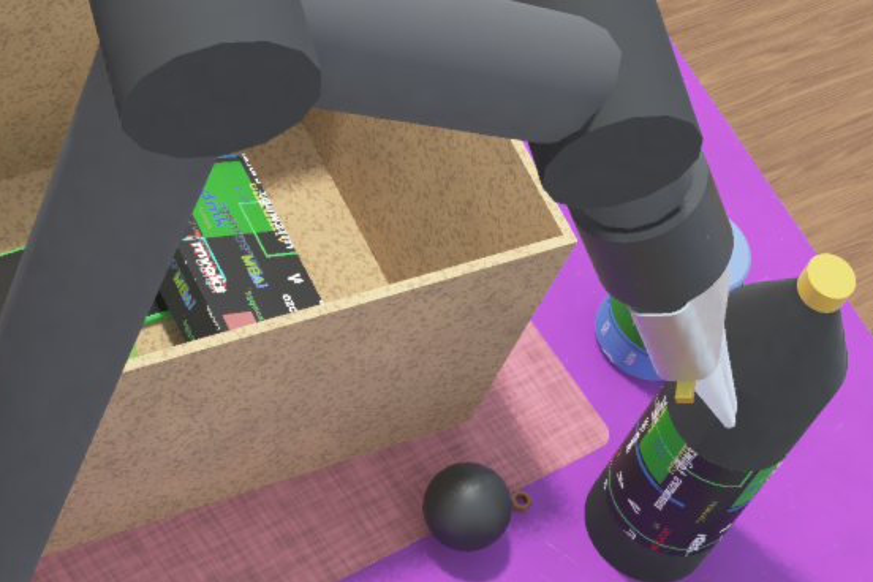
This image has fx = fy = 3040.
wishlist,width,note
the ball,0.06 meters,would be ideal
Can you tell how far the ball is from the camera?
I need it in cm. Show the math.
Real span ≈ 5.5 cm
Edges: (423, 506), (511, 506)
Span in pixels = 511 - 423 = 88 px
Distance from the camera = focal length × real span / span in pixels = 3040 × 5.5 / 88 = 190.0 cm
